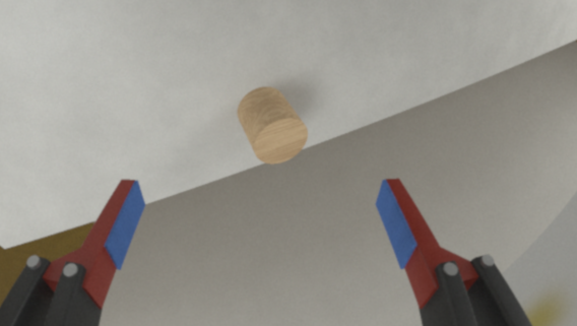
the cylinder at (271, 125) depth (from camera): 19.5 centimeters
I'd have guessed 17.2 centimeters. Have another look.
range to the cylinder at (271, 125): 19.5 centimeters
